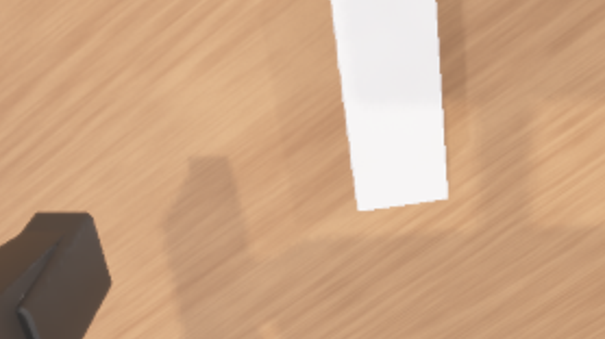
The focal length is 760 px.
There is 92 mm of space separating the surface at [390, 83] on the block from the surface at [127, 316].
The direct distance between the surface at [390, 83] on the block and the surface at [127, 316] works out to 92 mm.
